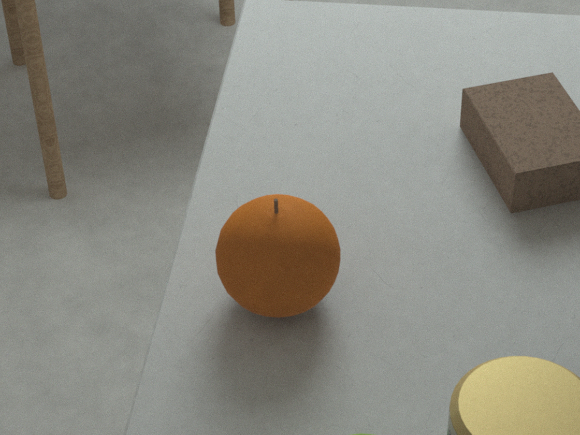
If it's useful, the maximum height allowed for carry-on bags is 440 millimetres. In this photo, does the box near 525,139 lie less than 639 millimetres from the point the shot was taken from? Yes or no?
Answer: no
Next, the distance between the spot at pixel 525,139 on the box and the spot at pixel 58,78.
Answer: about 1603 millimetres
